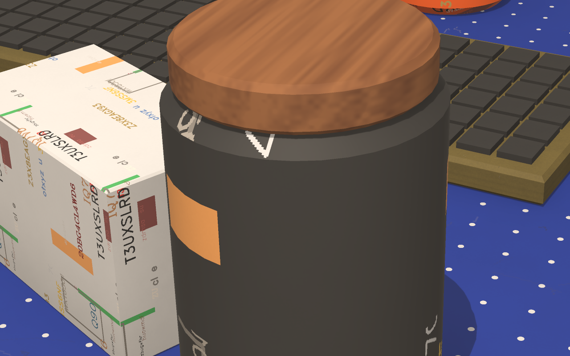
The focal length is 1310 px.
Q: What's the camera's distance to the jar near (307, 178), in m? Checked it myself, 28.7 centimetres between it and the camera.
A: 0.287
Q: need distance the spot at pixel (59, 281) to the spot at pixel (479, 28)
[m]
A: 0.275
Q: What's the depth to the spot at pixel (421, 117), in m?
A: 0.297
